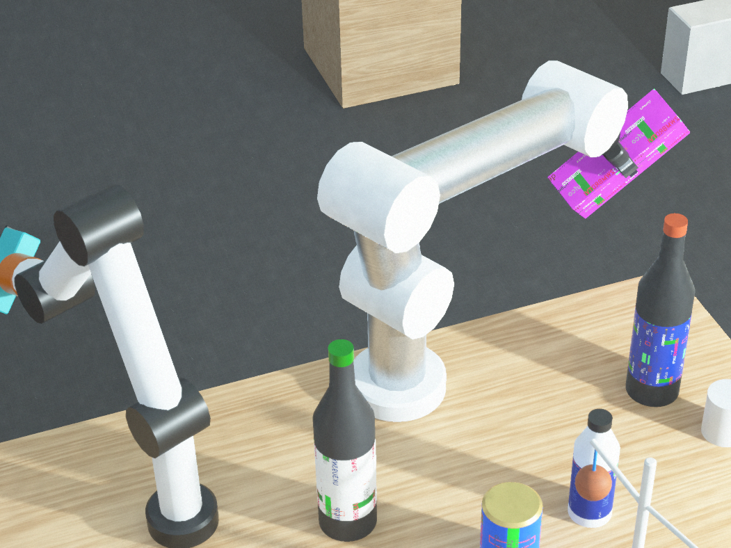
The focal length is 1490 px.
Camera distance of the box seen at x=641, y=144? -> The box seen at x=641, y=144 sits about 7.5 feet away.
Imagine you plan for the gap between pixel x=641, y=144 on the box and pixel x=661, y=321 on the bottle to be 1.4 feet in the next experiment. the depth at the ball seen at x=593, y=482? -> Roughly 5.6 feet from the viewpoint.
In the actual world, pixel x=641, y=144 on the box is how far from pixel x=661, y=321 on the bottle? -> About 1.3 feet.
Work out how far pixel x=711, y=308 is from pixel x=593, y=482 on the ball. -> I'd say 5.7 feet.
